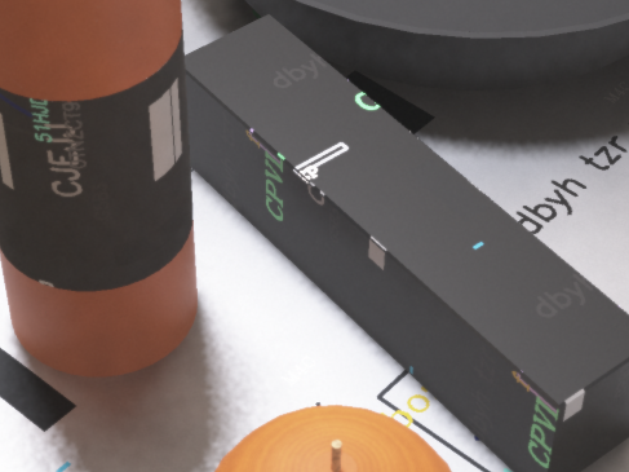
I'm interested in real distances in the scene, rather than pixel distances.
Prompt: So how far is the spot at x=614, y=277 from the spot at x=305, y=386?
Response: 0.112 metres.

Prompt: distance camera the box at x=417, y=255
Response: 0.519 metres.

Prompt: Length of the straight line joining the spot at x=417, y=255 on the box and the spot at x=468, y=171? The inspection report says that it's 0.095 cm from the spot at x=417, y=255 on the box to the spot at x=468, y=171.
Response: It looks closer to 0.095 metres, so I'd double-check that 0.095 cm.

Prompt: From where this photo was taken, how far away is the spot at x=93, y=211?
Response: 0.49 metres.

